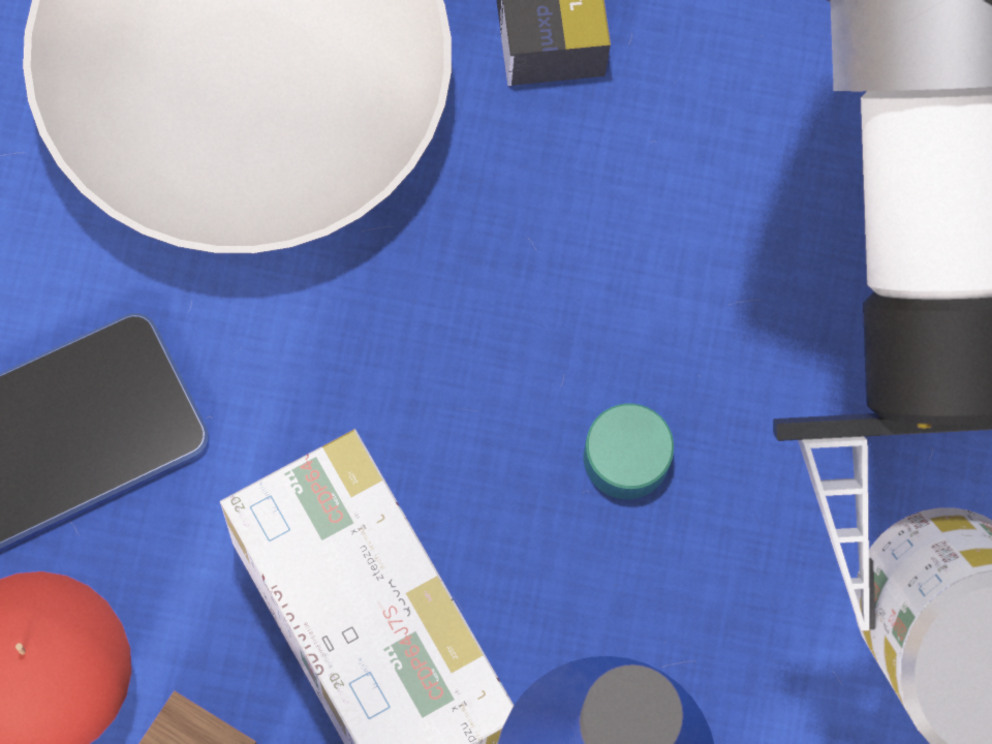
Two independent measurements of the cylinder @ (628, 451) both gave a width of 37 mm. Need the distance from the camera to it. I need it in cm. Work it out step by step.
Actual size ≈ 3.7 cm (as stated)
Edge pixels: (584, 451), (673, 451)
Apparent size = 673 - 584 = 89 px
Focal length ≈ 2700 px
Distance from the camera = focal length · actual size / apparent size = 2700 · 3.7 / 89 = 112.2 cm
